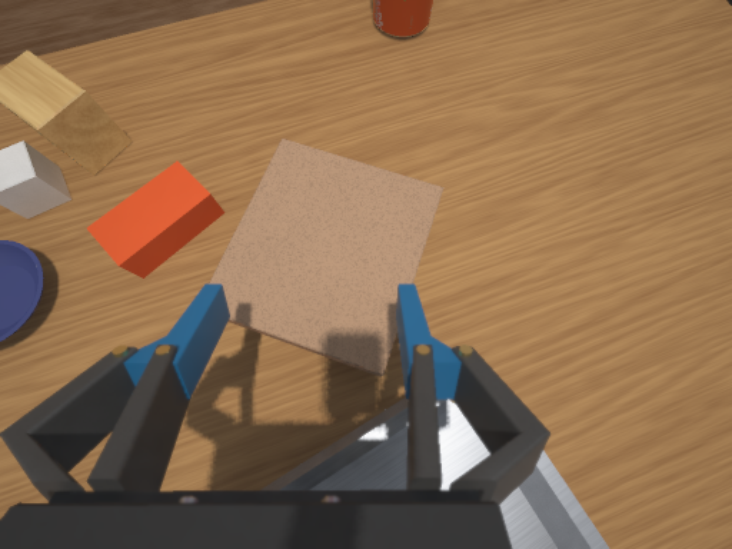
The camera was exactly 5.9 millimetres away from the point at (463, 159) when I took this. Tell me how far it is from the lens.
Roughly 292 millimetres. The 5.9 millimetres figure must have the wrong number or unit.
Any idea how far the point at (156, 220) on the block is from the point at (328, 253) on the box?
119 millimetres
